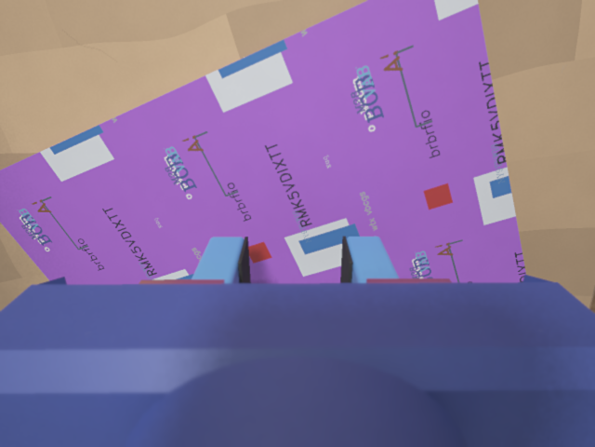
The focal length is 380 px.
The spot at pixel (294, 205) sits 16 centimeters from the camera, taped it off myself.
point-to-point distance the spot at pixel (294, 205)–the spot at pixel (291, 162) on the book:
2 centimeters
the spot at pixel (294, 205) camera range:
16 centimeters
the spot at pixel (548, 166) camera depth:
15 centimeters
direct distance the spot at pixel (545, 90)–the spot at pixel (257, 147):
11 centimeters
